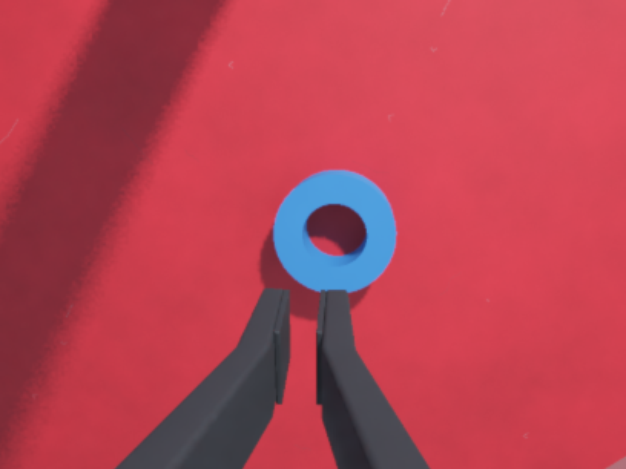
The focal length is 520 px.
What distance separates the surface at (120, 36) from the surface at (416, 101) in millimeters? Close to 152 millimetres.
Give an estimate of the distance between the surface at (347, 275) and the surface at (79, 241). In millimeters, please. Somewhere around 148 millimetres.
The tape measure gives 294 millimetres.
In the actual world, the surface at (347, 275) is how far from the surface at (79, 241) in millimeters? I get 294 millimetres.
